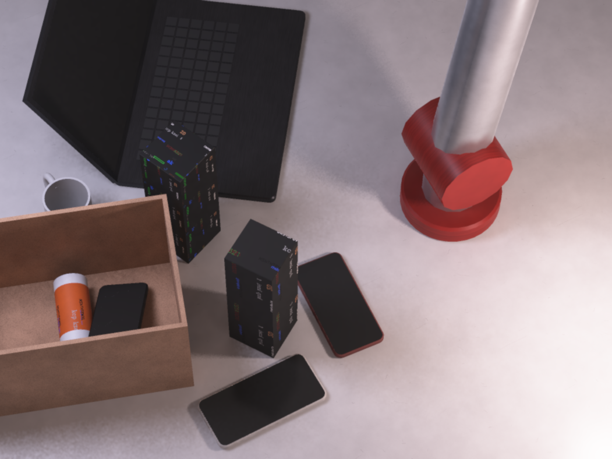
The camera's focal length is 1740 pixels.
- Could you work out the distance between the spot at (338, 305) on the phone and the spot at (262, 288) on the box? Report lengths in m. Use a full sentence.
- Between the spot at (338, 305) on the phone and the spot at (262, 288) on the box, the distance is 0.21 metres.
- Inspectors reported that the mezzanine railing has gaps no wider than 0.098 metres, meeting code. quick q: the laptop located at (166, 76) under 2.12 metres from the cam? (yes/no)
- no
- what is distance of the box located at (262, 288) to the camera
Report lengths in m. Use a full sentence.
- Along the camera's viewing axis, the box located at (262, 288) is 2.21 metres out.
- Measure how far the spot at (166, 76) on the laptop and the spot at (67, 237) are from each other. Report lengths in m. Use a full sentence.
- Going straight from the spot at (166, 76) on the laptop to the spot at (67, 237) covers 0.37 metres.
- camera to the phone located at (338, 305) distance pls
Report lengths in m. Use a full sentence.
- Relative to the camera, the phone located at (338, 305) sits at a depth of 2.39 metres.
